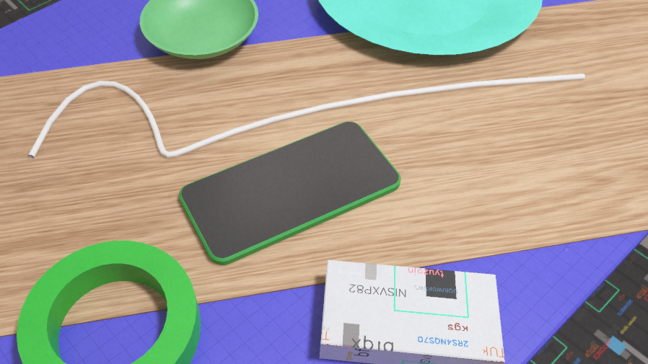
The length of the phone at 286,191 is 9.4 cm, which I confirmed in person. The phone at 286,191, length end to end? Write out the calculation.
True size = 9.4 cm, as given
Answer: 9.4 cm
